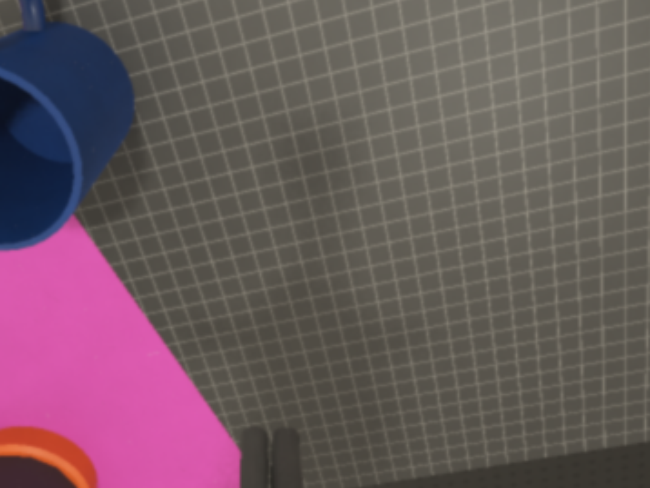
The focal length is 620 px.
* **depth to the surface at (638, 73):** 0.32 m
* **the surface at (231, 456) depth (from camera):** 0.416 m
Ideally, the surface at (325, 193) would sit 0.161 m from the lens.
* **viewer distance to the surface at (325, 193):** 0.334 m
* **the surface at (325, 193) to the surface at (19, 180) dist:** 0.155 m
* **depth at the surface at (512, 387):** 0.404 m
